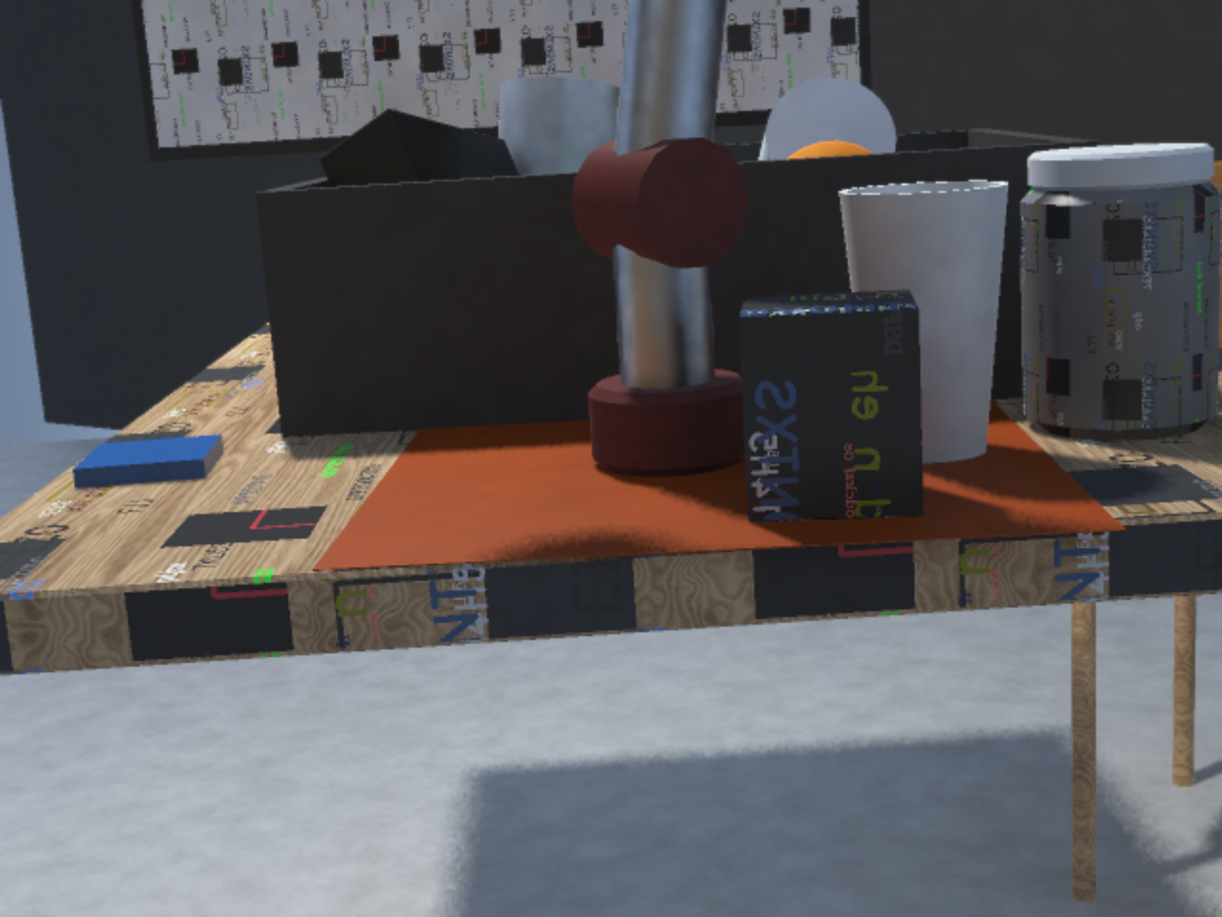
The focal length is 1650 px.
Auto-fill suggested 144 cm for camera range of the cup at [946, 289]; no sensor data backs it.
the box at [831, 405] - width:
6 cm.
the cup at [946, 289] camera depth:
65 cm.
